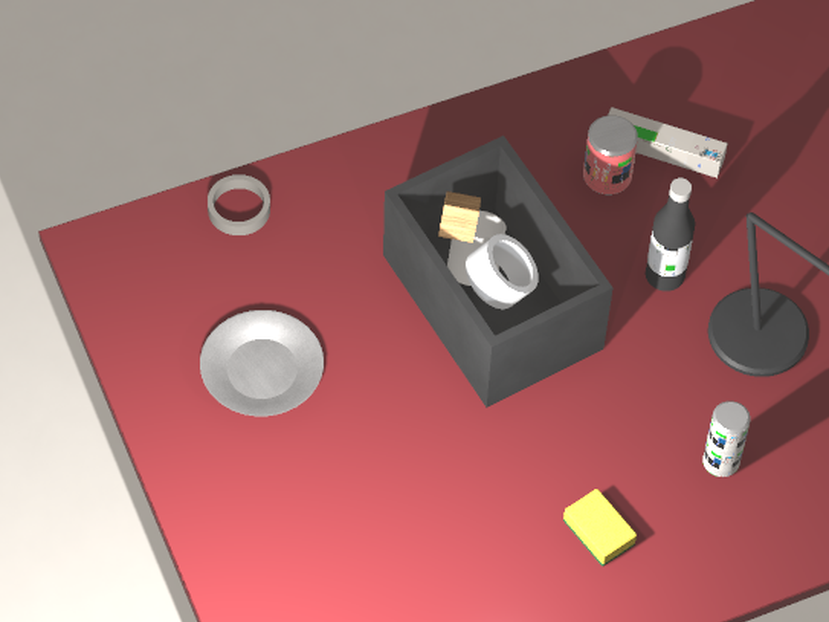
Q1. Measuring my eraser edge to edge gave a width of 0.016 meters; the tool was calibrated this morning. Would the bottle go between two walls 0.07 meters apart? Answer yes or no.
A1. Yes.

